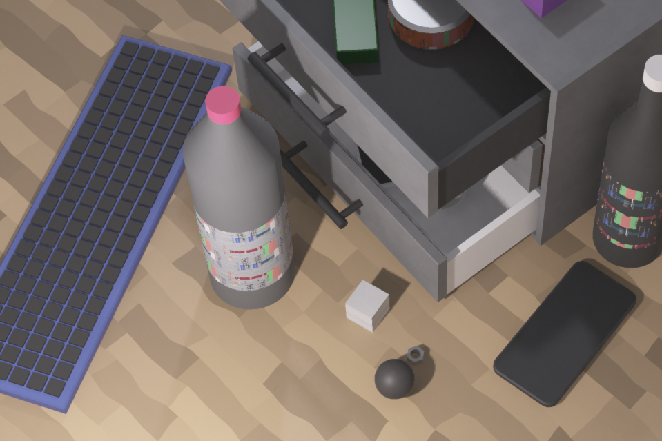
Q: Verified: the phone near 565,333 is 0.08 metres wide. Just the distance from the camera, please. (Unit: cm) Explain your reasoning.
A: Real size = 8.0 cm (your figure)
Edge pixels: (536, 310), (594, 356)
Apparent size = √((594 − 536)² + (356 − 310)²) = 74 px
Focal length ≈ 1770 px
Distance = focal length × real size ÷ apparent size = 1770 × 8.0 ÷ 74 = 191.4 cm
